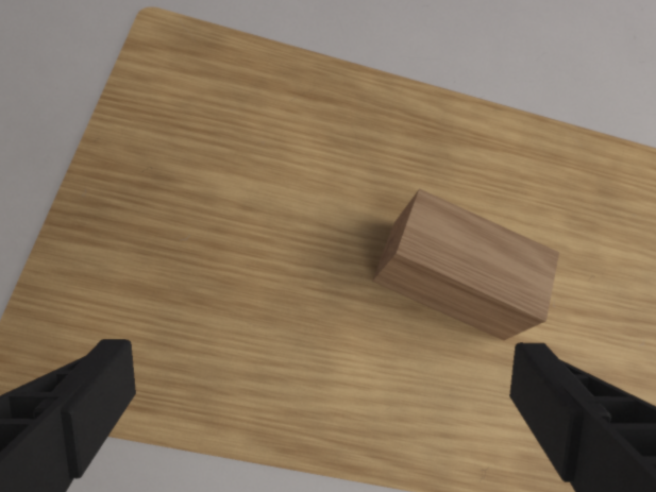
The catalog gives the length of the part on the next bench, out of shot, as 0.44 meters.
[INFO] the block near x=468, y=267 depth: 0.291 meters.
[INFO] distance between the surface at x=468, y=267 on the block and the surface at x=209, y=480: 0.175 meters.
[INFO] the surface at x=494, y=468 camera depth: 0.296 meters.
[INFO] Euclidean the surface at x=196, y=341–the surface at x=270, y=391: 0.049 meters.
